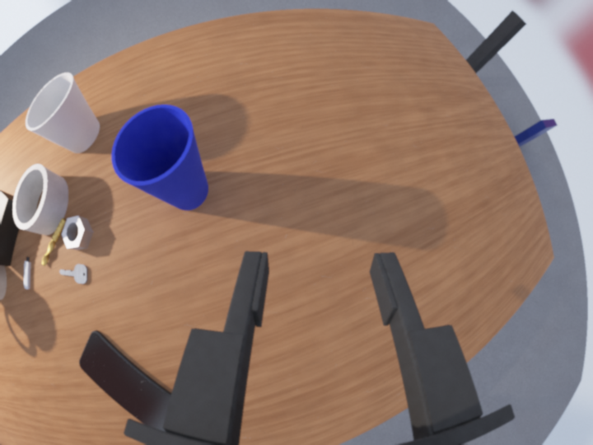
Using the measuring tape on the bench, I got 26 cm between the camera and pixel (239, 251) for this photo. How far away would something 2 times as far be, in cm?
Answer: Going by the figure you gave, it's 52 cm.
